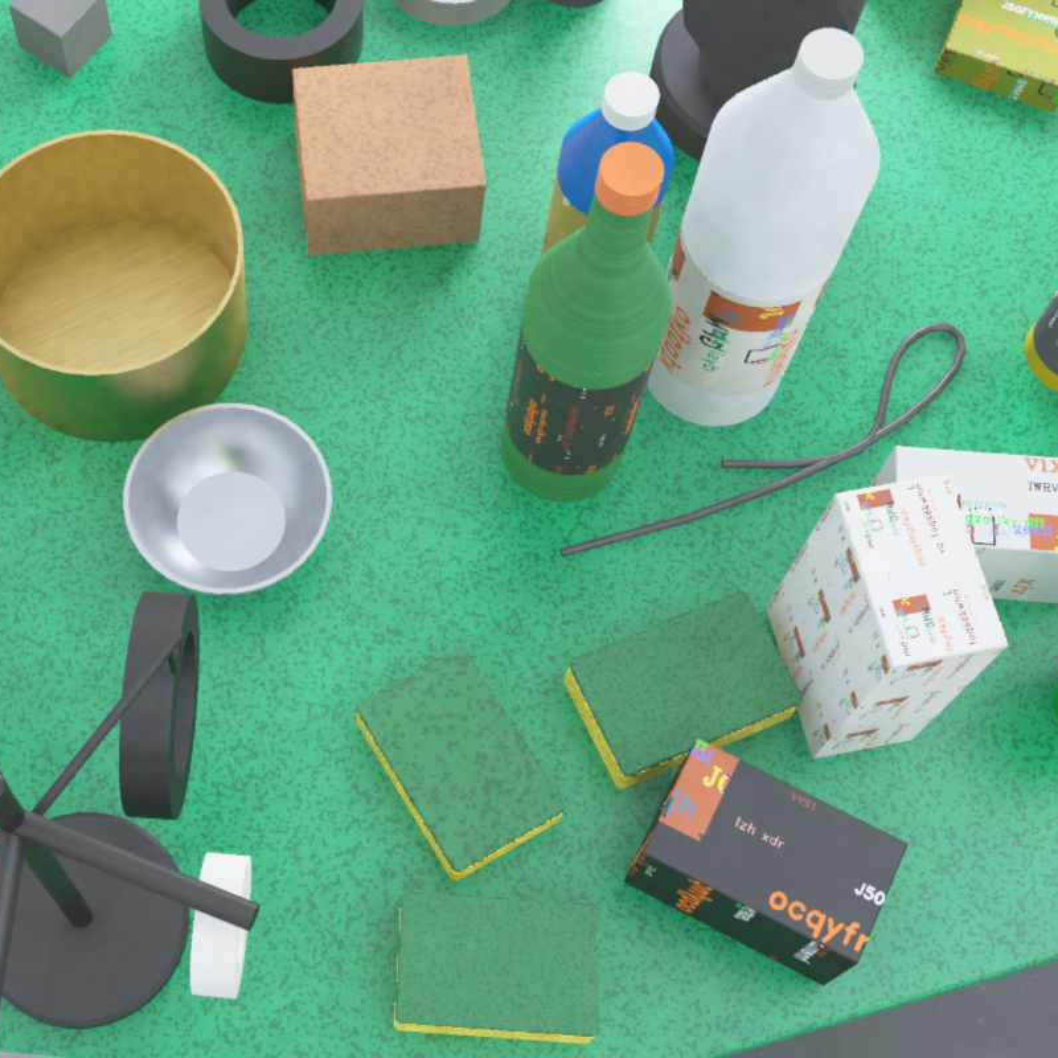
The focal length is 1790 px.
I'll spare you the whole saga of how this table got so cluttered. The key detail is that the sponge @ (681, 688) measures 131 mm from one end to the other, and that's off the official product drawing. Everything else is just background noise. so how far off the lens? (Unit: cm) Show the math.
Real size ≈ 13.1 cm (as stated)
Edges: (587, 728), (776, 648)
Apparent size = √((776 - 587)² + (728 - 648)²) = 205 px
Distance = focal length · real size / apparent size = 1790 · 13.1 / 205 = 114.4 cm
